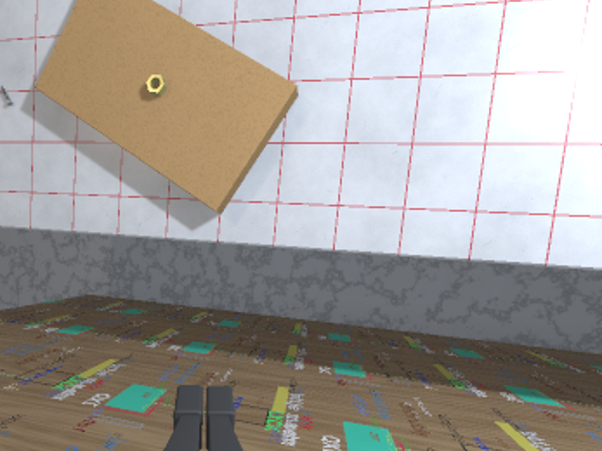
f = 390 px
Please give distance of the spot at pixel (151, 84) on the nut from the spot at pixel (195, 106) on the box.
Looks like 4.9 cm.
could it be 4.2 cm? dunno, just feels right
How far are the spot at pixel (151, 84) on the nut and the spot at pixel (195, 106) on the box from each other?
~4.9 cm
